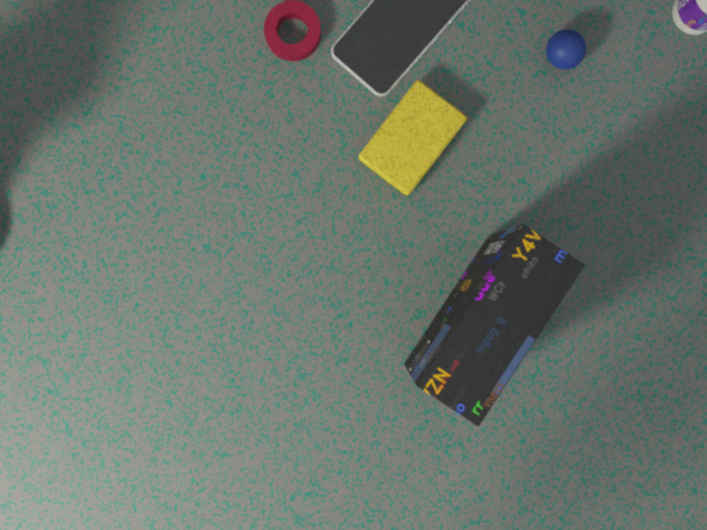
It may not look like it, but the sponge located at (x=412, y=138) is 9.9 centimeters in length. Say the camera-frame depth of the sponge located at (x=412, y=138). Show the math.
True span = 9.9 cm (as stated)
Edges: (382, 177), (442, 98)
Span in the image = √((442 − 382)² + (177 − 98)²) = 99 px
Focal length ≈ 890 px
Distance = focal length × true span / span in the image = 890 × 9.9 / 99 = 89.0 cm
